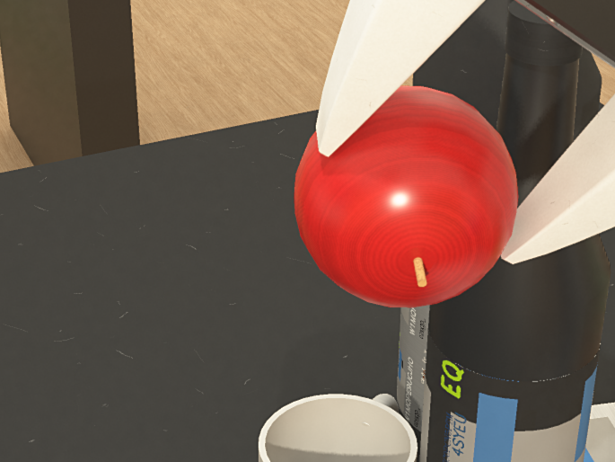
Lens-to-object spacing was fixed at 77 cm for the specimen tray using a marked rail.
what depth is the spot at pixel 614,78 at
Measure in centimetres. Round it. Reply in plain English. The spot at pixel 614,78 sits about 326 cm away.
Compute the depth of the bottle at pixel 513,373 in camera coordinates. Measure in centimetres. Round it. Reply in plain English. It's 57 cm away.
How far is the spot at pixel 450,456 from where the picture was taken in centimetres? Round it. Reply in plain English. Close to 61 cm.
